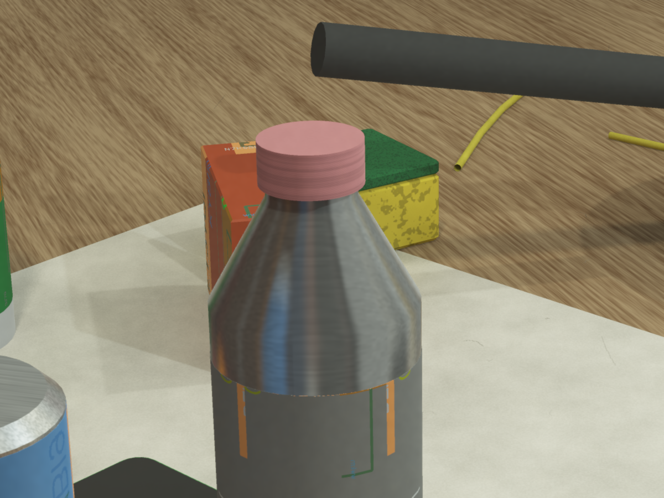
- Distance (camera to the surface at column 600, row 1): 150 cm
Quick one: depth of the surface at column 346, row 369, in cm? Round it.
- The camera is 61 cm from the surface at column 346, row 369.
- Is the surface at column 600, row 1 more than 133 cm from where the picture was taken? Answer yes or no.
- Yes
